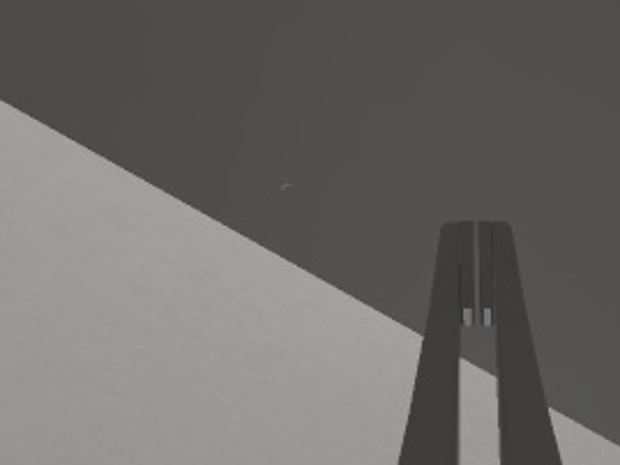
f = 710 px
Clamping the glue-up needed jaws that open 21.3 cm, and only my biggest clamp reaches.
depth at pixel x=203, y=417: 160.8 cm
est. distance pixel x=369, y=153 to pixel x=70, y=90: 11.4 cm
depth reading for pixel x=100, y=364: 155.1 cm
